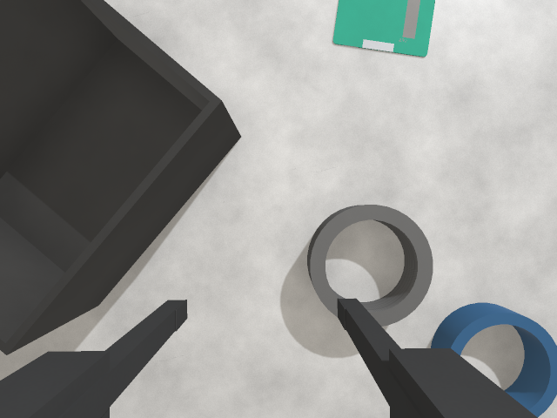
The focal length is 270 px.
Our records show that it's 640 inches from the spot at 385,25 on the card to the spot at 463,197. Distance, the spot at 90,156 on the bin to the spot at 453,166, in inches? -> roughly 13 inches
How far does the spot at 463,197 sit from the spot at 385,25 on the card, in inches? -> That 640 inches doesn't fit this picture. I'd estimate 7 inches.
